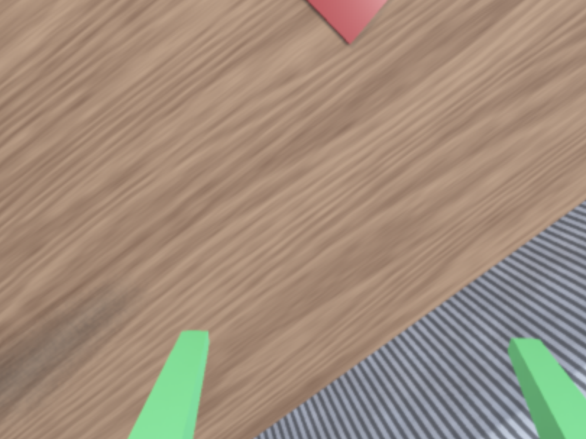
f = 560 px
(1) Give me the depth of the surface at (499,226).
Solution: 13.2 inches
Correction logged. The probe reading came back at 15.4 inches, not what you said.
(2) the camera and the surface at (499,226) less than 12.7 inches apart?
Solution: Nope
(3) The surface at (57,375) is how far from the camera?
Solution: 13.9 inches
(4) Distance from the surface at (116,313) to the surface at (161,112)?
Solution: 5.1 inches
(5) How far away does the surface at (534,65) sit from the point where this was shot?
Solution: 14.4 inches
